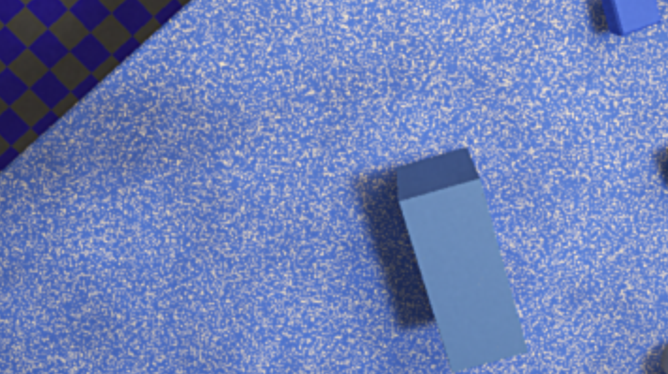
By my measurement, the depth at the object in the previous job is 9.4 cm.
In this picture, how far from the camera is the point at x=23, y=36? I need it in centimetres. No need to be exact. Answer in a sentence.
The camera is separated from the point at x=23, y=36 by 107 cm.
